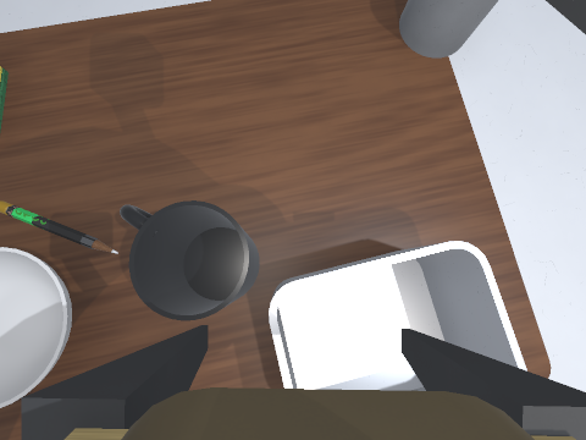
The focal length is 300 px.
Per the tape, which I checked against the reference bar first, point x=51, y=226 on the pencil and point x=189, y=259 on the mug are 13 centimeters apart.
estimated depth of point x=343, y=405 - 6.6 centimeters
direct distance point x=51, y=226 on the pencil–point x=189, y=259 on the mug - 13 centimeters
